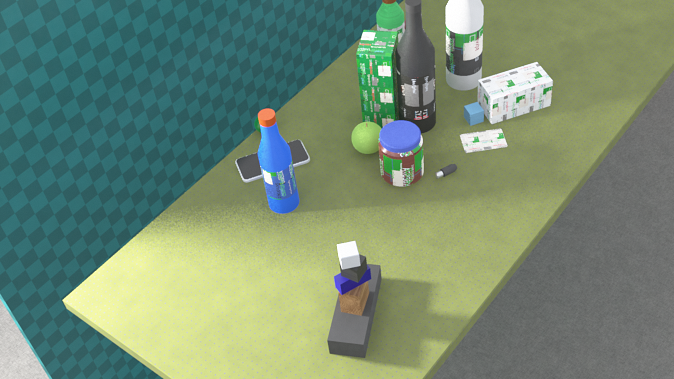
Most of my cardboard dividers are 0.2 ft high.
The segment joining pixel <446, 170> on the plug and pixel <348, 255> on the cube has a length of 1.4 ft.
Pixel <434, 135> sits 6.1 ft from the camera.
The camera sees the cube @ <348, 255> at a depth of 4.6 ft.
